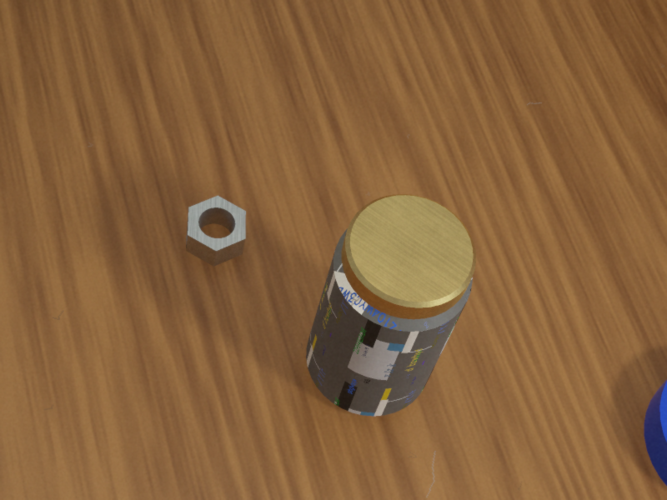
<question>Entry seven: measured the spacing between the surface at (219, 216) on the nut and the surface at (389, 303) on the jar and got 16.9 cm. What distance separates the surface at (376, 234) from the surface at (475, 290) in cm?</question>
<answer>~15 cm</answer>
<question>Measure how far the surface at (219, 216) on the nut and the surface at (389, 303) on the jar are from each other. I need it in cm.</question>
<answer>16.9 cm</answer>
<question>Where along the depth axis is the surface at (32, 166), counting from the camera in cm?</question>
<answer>~71.7 cm</answer>
